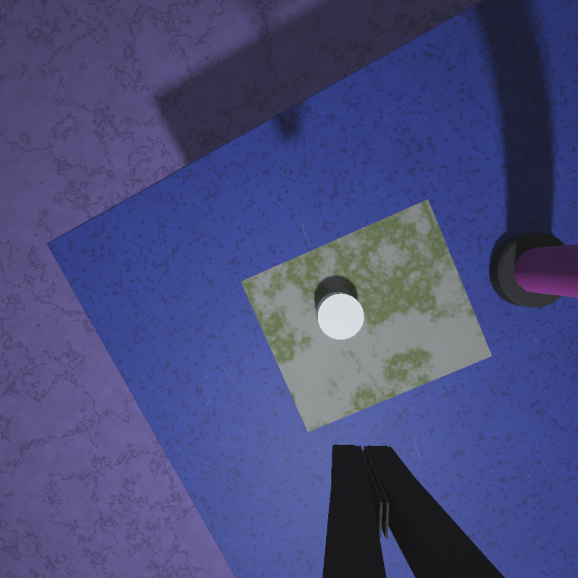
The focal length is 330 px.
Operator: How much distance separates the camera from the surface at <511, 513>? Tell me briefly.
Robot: Roughly 0.427 m from the viewpoint.
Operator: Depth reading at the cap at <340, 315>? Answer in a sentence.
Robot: Its depth is about 0.384 m.
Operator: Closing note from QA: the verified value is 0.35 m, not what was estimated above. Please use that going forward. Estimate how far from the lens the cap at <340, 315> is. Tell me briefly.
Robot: Using the given value, 0.35 m.
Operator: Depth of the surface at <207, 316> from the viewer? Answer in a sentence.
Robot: It's 0.381 m away.
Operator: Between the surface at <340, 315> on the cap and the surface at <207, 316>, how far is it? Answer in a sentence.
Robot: It comes to 0.153 m.
